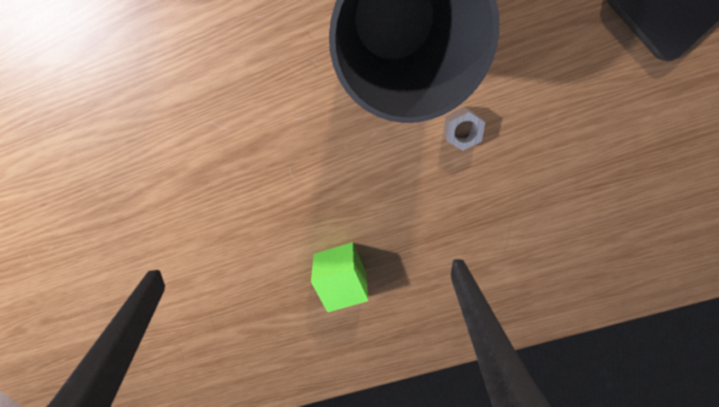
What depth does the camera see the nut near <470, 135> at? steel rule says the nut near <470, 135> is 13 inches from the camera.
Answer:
The range from the camera to the nut near <470, 135> is 13 inches.
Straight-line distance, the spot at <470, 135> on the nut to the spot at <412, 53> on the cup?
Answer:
In the real scene, the spot at <470, 135> on the nut and the spot at <412, 53> on the cup are separated by 3.2 inches, point to point.
